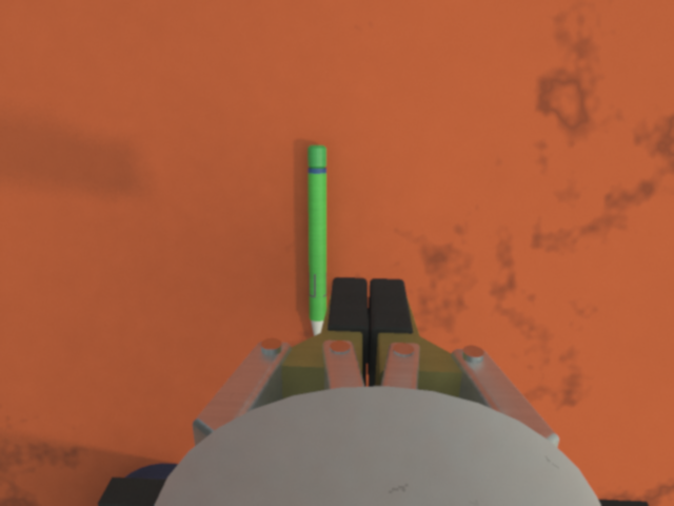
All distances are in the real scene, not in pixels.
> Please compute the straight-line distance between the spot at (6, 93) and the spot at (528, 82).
The distance from the spot at (6, 93) to the spot at (528, 82) is 0.226 m.
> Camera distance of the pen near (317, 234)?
Relative to the camera, the pen near (317, 234) sits at a depth of 0.23 m.
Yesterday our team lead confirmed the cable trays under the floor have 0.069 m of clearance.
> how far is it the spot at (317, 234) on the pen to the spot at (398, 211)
The spot at (317, 234) on the pen and the spot at (398, 211) are 0.039 m apart.
